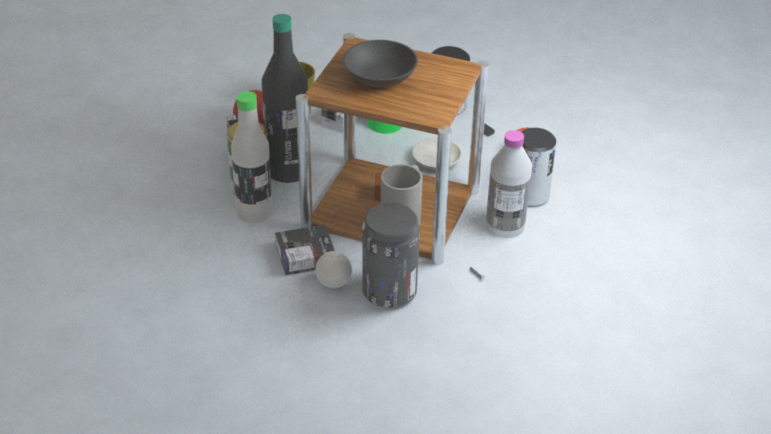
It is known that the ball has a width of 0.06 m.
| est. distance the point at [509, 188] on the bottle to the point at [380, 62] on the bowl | 0.31 m |
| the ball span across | 0.06 m |
